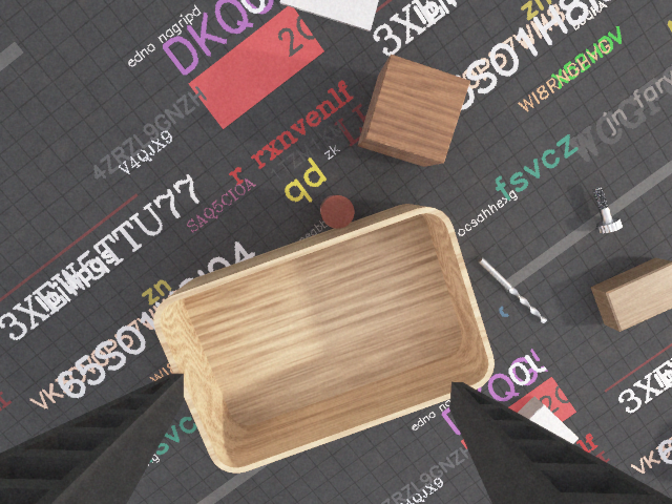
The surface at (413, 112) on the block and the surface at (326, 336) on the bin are 15.7cm apart.
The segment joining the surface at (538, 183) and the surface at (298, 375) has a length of 21.1cm.
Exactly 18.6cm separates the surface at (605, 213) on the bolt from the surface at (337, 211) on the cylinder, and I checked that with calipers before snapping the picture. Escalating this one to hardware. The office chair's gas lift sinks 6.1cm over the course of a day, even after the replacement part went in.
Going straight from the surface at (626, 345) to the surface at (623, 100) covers 17.7cm.
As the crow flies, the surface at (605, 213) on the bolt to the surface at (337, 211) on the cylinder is 18.6cm.
